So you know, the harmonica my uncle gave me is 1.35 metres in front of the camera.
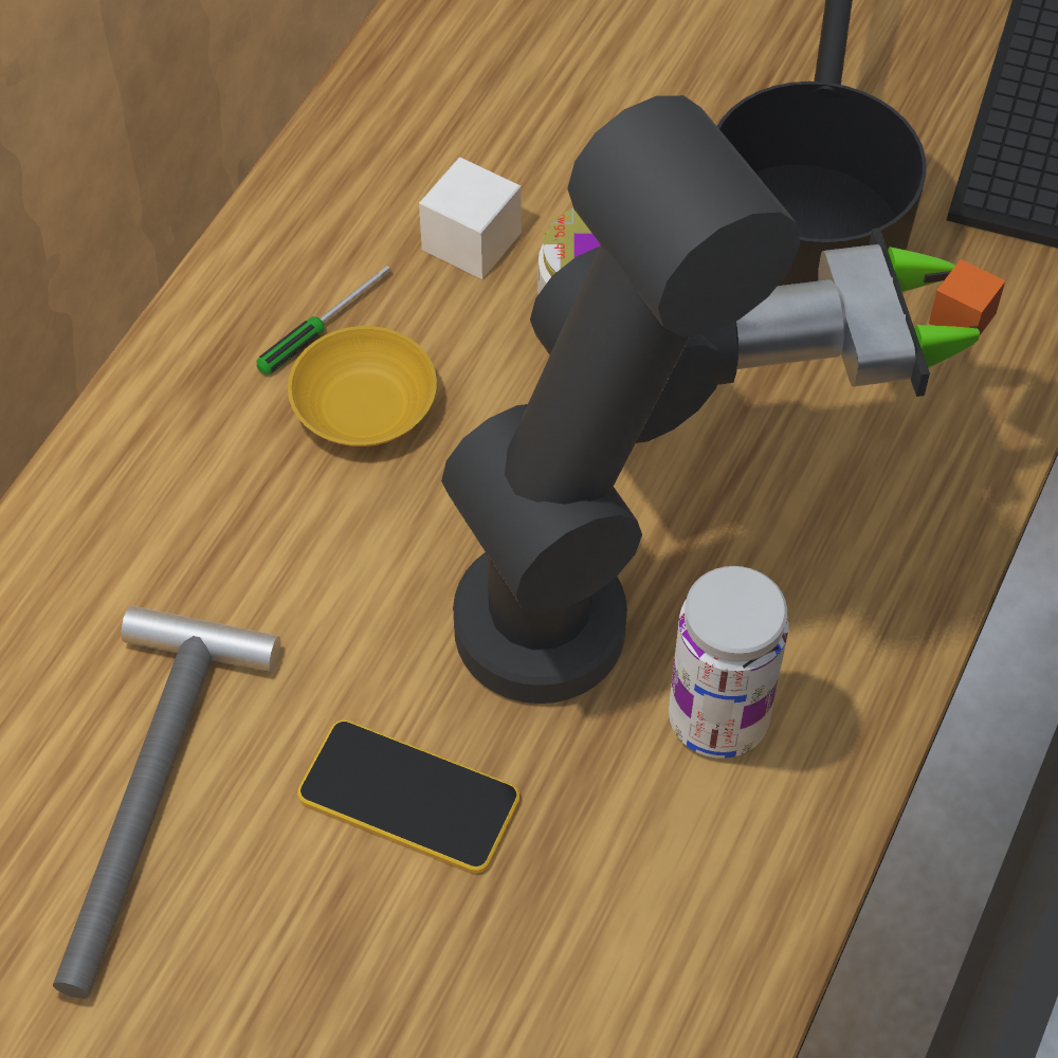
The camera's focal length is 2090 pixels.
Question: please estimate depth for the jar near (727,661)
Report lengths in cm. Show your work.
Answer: Real span ≈ 6.9 cm
Edges: (675, 651), (779, 672)
Span in the image = sqrt((779 - 675)^2 + (672 - 651)^2) = 106 px
Distance from the camera = focal length * real span / span in the image = 2090 * 6.9 / 106 = 136.0 cm
